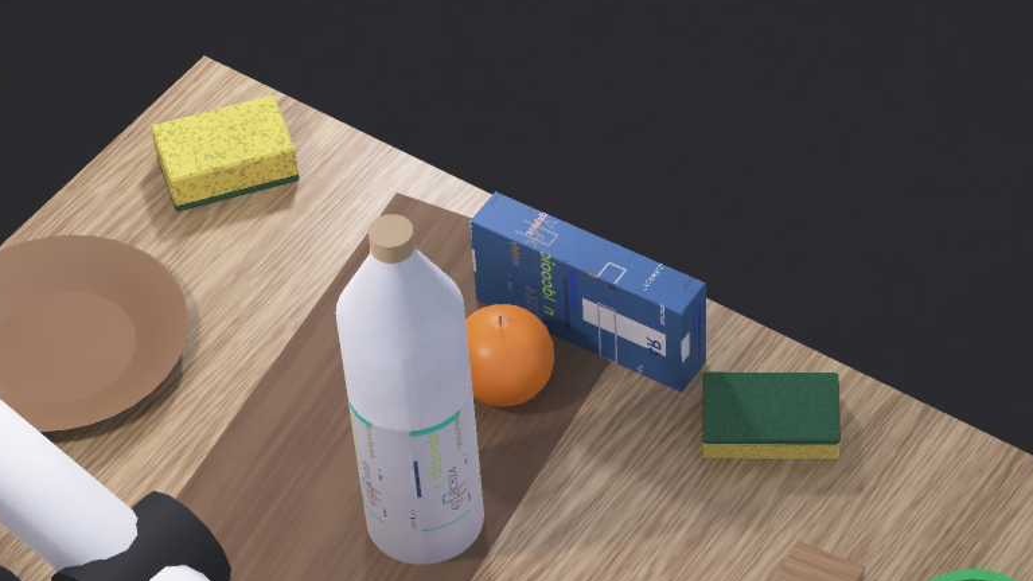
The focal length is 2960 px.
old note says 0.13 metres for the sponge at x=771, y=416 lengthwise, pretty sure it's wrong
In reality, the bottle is 0.09 metres wide.
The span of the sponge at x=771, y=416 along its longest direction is 0.1 metres.
